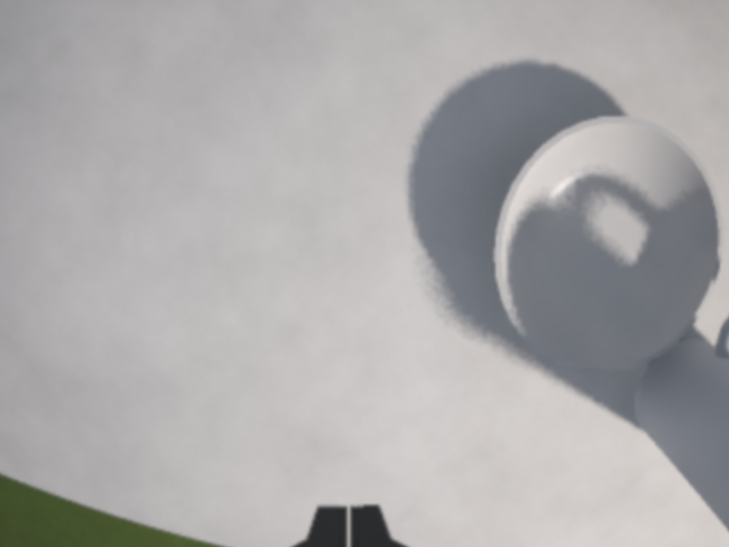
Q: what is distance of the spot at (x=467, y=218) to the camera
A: 25.3 centimeters
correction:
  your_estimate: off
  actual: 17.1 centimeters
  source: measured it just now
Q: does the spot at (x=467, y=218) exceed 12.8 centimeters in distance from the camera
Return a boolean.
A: true
